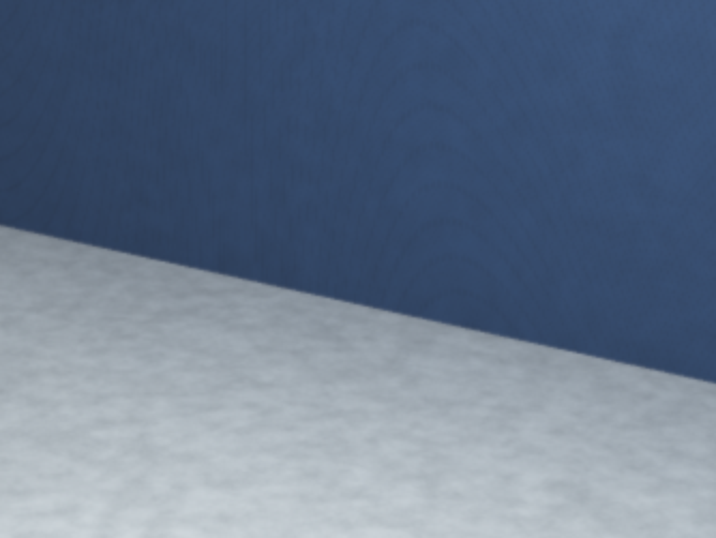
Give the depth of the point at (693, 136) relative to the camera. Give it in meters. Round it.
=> 3.8 m
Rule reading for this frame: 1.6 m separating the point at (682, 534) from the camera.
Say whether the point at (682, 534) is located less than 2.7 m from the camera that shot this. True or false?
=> true
